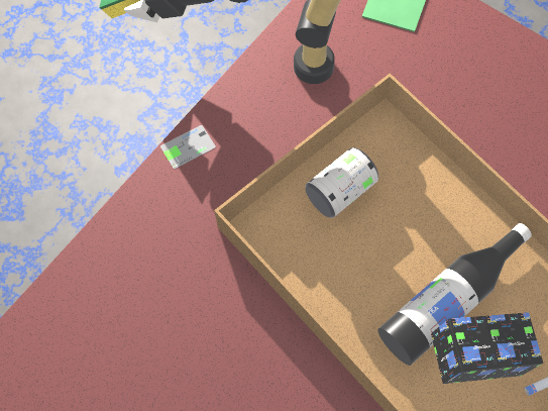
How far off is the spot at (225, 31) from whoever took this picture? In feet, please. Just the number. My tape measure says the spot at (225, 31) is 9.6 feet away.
9.6

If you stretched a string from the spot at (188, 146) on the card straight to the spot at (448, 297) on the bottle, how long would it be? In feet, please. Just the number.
1.9

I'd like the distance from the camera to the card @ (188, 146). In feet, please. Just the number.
5.6

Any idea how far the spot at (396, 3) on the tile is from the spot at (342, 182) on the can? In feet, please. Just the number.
1.6

